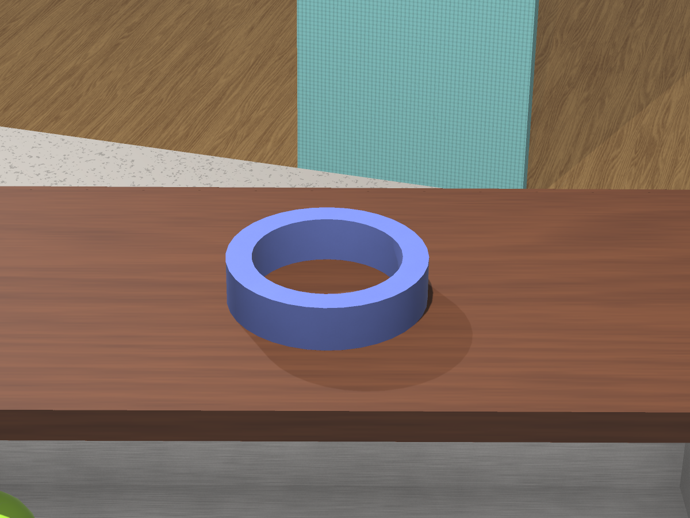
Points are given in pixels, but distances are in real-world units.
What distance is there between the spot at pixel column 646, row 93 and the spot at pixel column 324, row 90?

88.6 centimetres

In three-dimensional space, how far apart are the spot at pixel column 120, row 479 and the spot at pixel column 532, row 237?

25.8 centimetres

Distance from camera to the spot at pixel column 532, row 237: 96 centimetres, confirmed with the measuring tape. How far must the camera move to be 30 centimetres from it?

66 centimetres

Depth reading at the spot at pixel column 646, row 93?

406.1 centimetres

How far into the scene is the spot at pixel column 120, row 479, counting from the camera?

95.5 centimetres

